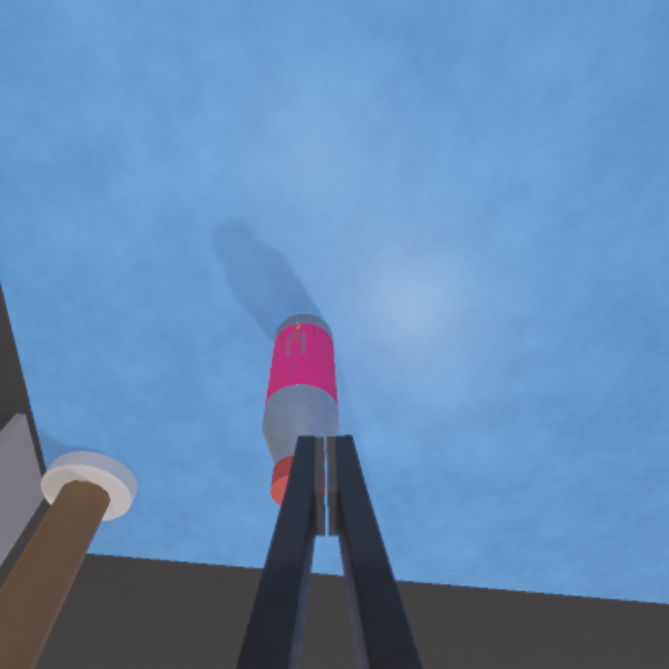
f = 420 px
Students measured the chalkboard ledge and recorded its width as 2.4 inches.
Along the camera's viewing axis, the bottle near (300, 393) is 10.2 inches out.
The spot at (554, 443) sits 17.2 inches from the camera.
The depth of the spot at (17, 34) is 9.5 inches.
